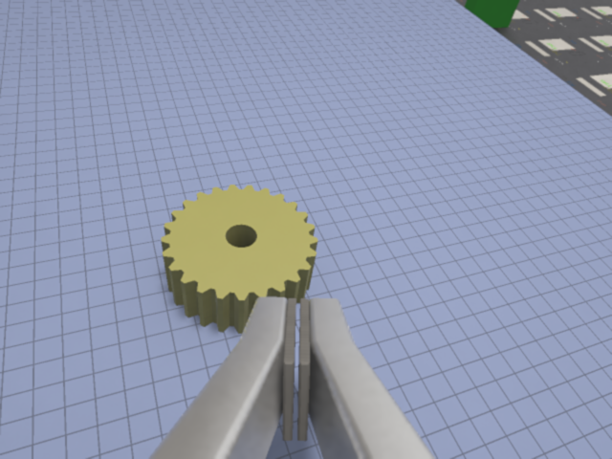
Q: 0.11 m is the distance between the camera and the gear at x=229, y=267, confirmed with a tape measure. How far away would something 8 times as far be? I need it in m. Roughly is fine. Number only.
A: 0.88
